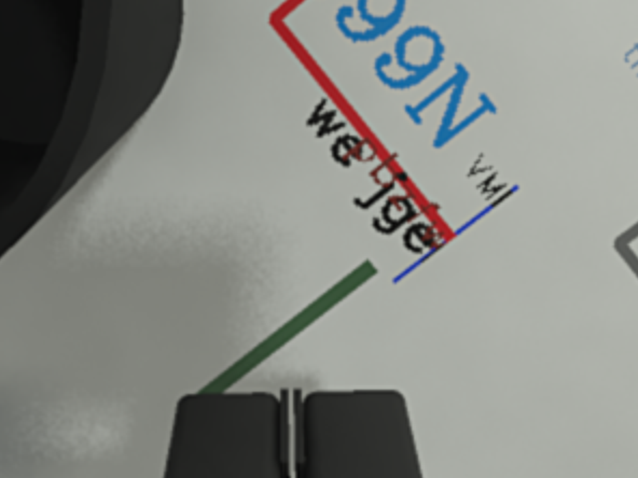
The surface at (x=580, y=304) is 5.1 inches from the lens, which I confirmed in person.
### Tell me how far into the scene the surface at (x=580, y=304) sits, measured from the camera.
5.1 inches

